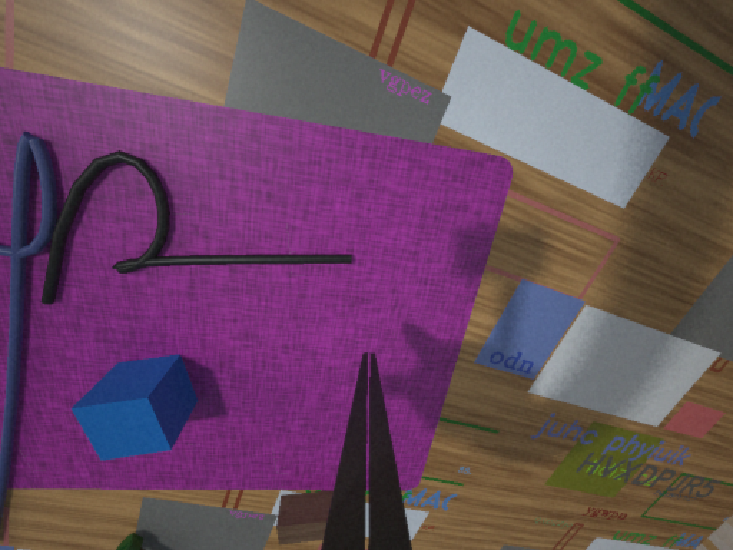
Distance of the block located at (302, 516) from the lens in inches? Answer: Close to 9.9in.
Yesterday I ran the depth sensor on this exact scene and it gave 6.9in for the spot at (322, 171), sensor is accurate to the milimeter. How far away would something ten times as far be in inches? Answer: That would be 69in.
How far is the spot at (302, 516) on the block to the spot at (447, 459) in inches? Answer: 5in
